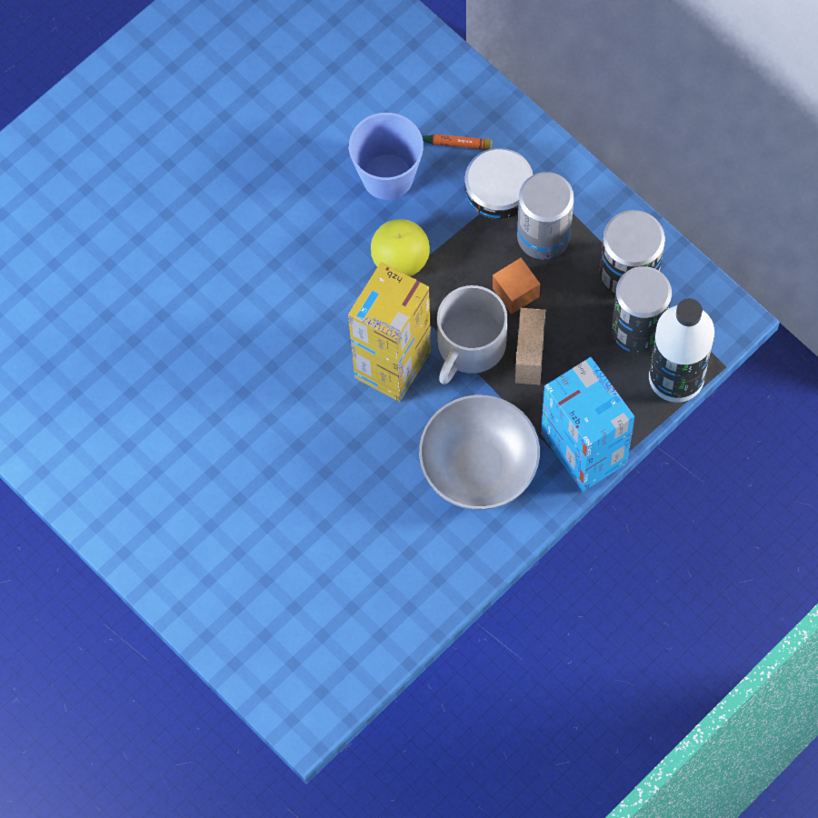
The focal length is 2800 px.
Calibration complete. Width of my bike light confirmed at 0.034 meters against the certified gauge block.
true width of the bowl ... 0.14 meters
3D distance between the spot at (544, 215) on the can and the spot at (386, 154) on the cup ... 0.27 meters
